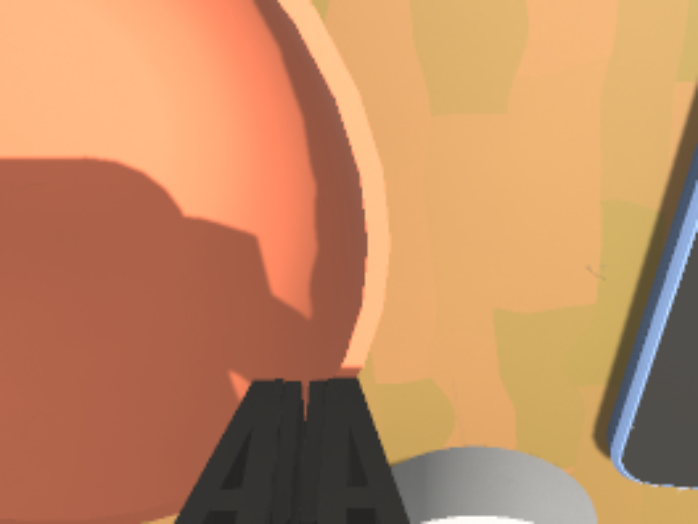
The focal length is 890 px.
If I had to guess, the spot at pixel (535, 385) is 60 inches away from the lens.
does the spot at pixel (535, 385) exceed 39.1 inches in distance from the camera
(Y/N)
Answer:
N
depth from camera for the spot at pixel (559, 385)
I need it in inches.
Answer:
Approximately 7.3 inches
